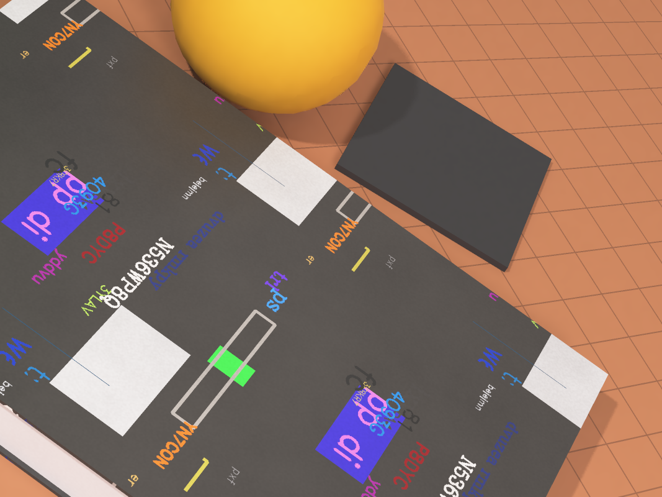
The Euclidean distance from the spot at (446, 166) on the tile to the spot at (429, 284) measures 73 mm.
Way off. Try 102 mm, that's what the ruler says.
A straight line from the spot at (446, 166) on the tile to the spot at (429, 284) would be 102 mm long.
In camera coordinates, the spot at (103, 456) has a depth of 567 mm.
